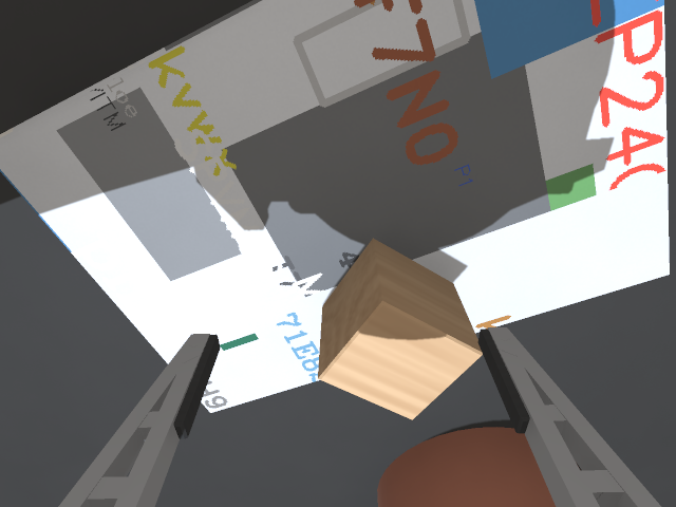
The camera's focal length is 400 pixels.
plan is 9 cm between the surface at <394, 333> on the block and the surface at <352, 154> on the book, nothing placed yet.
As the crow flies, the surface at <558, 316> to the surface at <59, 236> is 18.9 cm.
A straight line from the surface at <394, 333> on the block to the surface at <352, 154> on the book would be 5 cm long.
